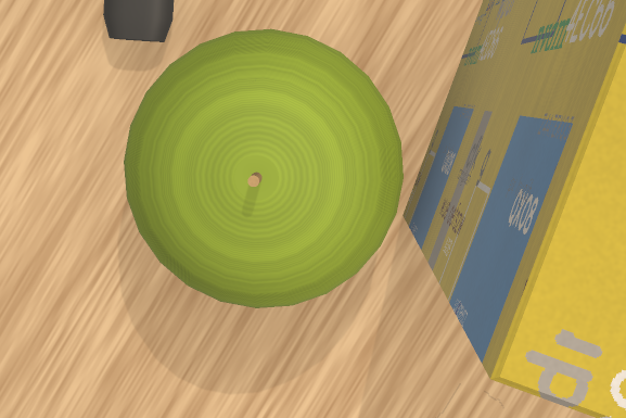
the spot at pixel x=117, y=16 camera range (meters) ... 0.318
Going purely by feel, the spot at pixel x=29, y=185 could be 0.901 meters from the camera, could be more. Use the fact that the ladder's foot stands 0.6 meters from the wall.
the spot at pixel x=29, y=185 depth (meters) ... 0.337
